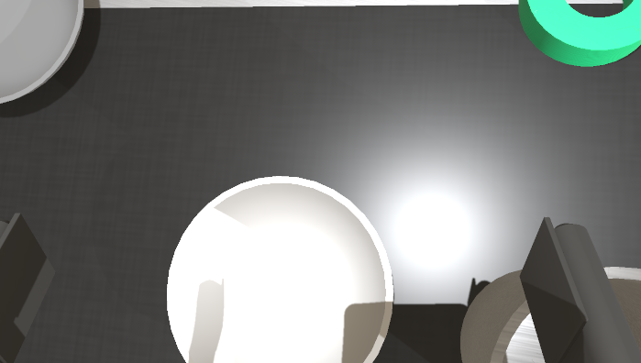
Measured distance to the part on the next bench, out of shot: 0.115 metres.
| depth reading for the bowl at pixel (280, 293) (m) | 0.252 |
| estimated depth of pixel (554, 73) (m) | 0.25 |
